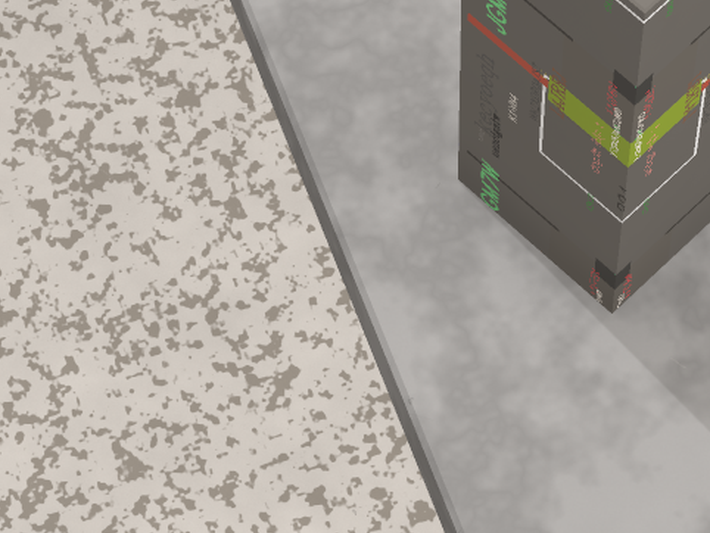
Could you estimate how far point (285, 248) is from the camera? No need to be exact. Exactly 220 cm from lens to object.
220 cm
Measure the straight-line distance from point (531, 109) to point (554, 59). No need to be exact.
5 cm
